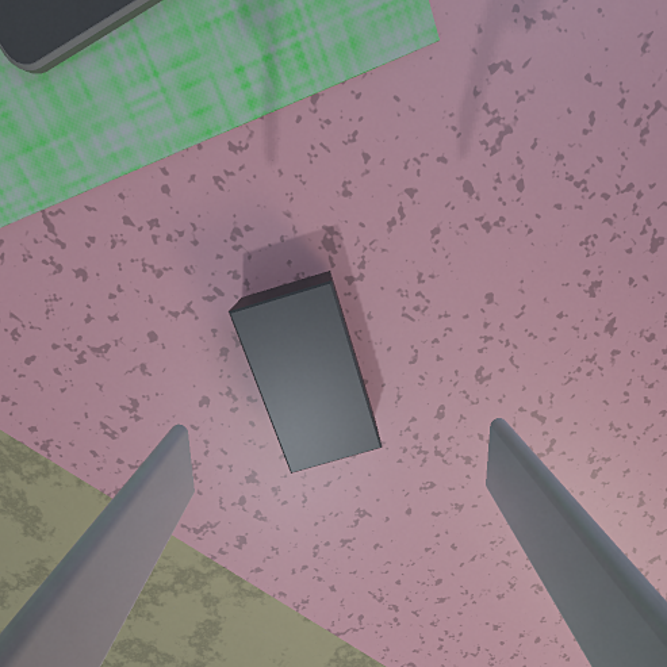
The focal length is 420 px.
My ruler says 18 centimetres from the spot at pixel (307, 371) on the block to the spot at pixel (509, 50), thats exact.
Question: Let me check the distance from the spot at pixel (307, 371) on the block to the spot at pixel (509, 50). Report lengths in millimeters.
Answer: 180 millimetres

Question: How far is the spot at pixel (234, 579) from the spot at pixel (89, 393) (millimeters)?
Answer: 1116 millimetres

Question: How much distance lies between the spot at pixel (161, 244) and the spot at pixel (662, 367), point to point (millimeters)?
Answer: 293 millimetres

